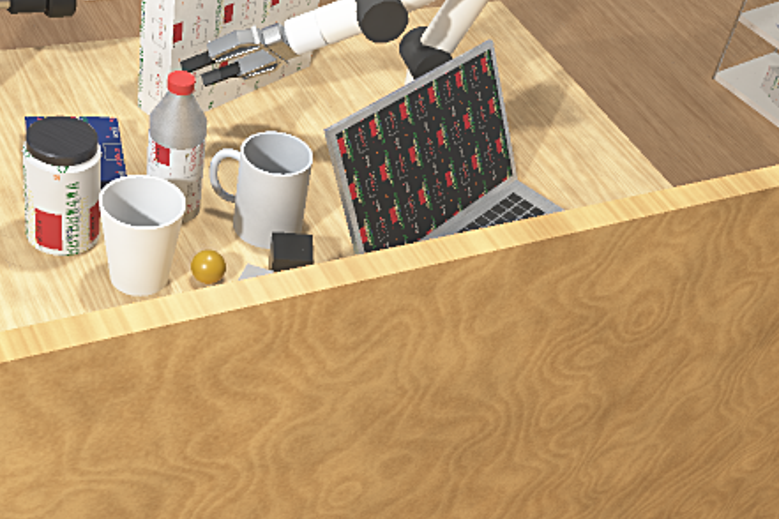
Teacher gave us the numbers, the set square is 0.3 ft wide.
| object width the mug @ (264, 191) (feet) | 0.3 |
